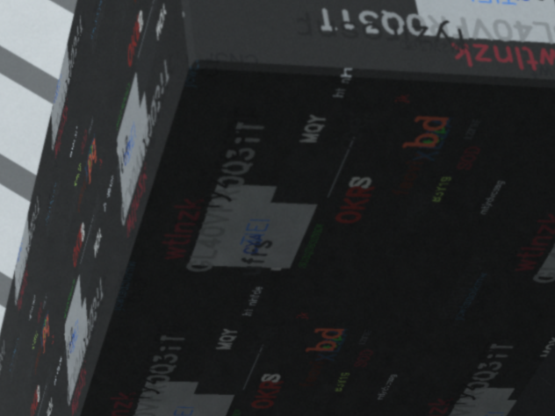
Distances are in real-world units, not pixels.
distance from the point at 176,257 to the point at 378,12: 5.1 centimetres
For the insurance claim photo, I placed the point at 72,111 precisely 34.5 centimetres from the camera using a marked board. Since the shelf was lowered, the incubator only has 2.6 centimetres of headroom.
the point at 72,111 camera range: 34.5 centimetres
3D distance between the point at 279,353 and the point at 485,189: 5.1 centimetres
